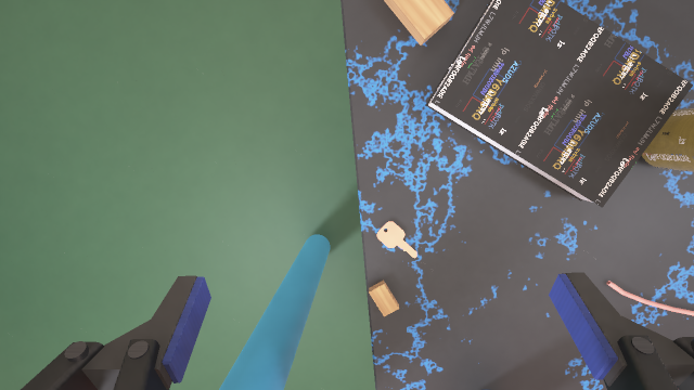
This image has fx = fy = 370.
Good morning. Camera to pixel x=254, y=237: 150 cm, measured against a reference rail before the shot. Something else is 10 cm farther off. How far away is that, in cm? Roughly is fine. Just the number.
160
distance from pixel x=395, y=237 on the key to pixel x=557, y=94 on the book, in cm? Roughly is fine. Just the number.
22
